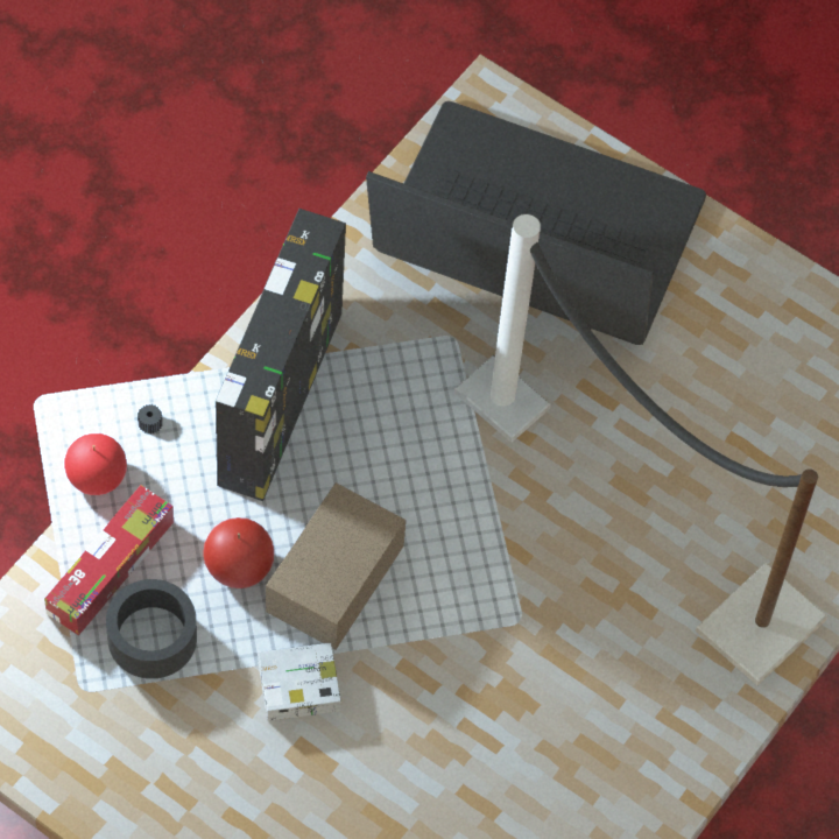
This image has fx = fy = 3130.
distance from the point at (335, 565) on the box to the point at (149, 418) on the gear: 0.3 meters.
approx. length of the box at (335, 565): 0.17 meters.
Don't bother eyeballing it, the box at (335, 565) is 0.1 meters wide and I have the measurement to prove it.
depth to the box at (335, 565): 3.39 meters.
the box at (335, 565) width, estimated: 0.1 meters.
